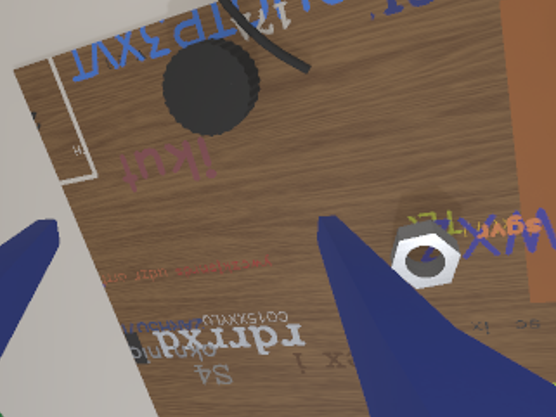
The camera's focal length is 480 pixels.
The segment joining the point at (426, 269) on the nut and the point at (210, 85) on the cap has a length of 162 millimeters.
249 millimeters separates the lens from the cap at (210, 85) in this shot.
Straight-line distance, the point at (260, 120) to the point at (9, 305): 205 millimeters.
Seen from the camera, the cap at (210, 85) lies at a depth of 249 millimeters.
